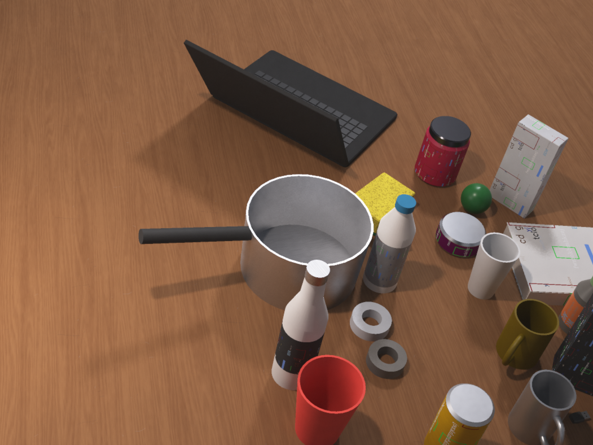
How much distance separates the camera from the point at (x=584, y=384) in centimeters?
approx. 126.1cm
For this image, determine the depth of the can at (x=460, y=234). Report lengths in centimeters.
approx. 143.2cm
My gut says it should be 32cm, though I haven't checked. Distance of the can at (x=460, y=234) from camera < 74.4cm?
no
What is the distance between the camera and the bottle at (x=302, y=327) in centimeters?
approx. 110cm
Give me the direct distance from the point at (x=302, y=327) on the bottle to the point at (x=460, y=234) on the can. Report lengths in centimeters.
approx. 44.8cm
